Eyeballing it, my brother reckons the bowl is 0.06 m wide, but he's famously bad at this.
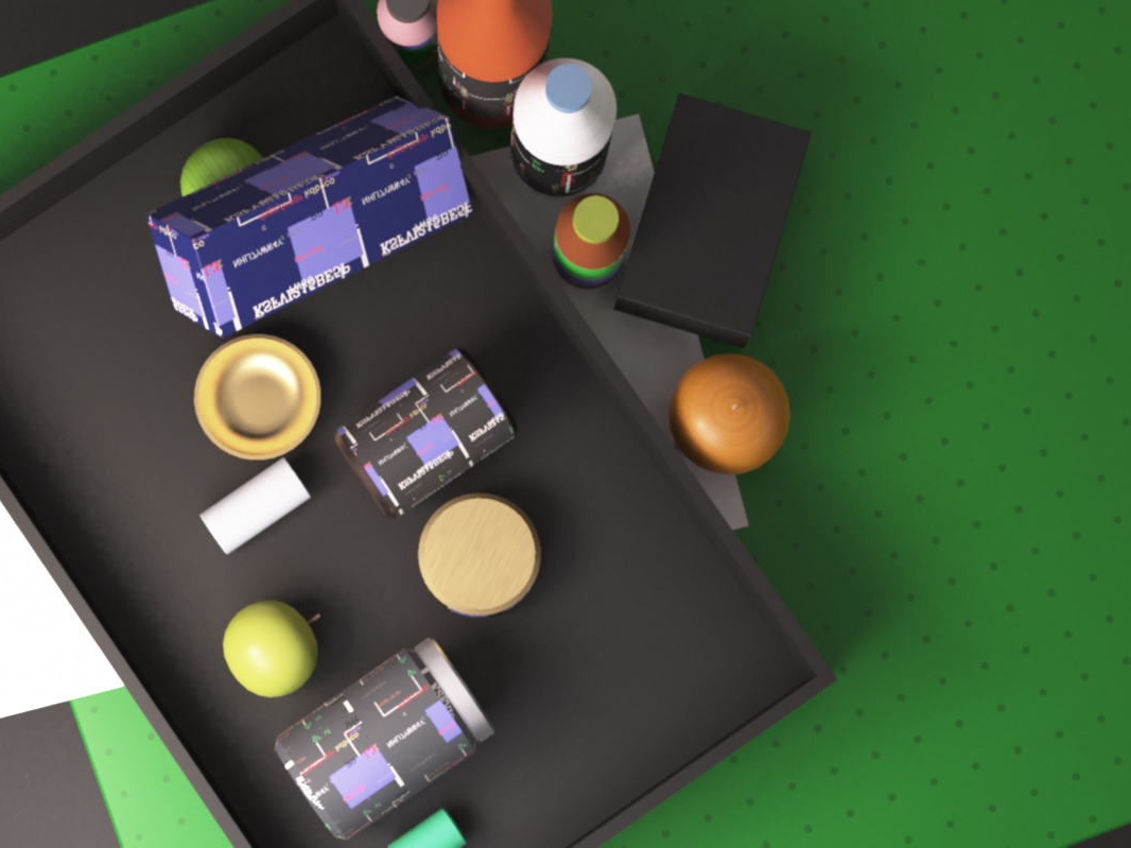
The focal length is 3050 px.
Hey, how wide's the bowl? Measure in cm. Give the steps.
Depth ≈ 214.8 cm
Opposite edges: (194, 396), (319, 396)
Span in the image = 319 − 194 = 125 px
Physical span = depth × span in the image ÷ focal length = 214.8 × 125 ÷ 3050 = 8.8 cm
